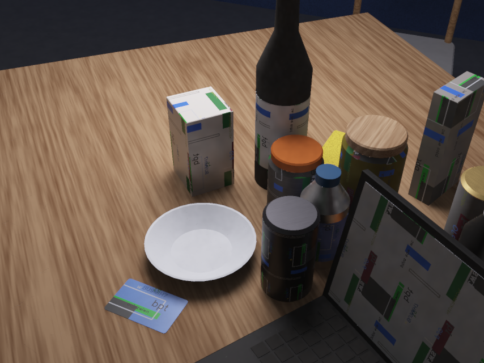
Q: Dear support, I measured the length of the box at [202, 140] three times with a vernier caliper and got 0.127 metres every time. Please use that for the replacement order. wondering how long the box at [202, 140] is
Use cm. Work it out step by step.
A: Physical size = 12.7 cm (given)
Answer: 12.7 cm
